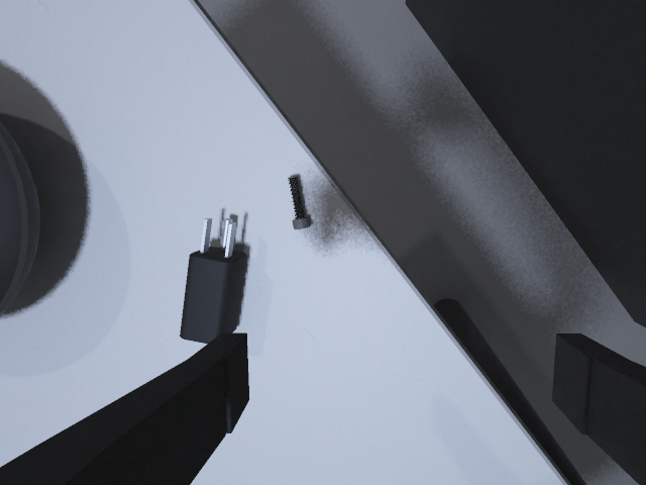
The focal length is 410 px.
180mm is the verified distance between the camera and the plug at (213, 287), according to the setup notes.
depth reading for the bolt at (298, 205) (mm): 189
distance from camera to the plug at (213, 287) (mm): 180
